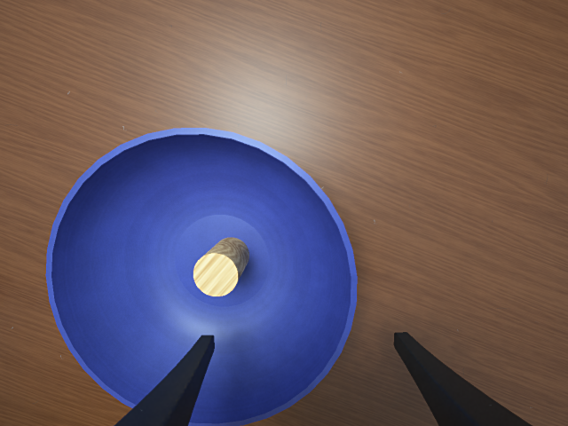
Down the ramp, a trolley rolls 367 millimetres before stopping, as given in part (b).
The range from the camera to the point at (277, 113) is 179 millimetres.
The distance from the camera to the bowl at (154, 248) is 189 millimetres.
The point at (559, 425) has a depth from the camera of 201 millimetres.
